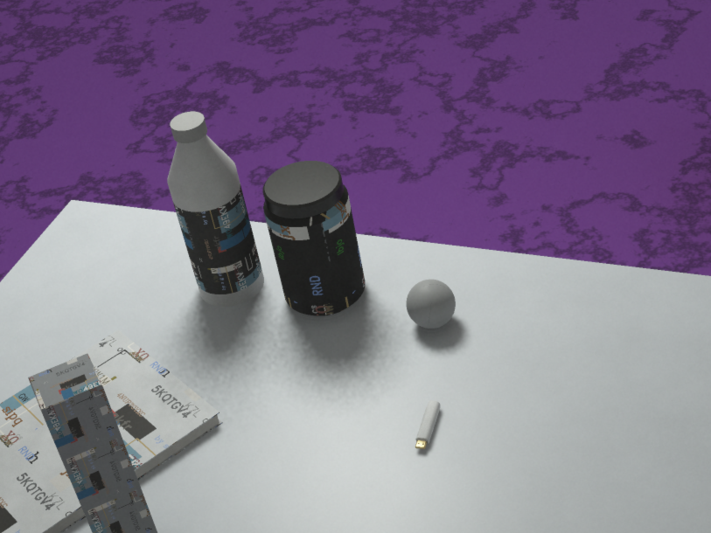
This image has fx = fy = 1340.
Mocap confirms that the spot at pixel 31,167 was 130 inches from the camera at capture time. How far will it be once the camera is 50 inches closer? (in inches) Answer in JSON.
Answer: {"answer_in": 80}
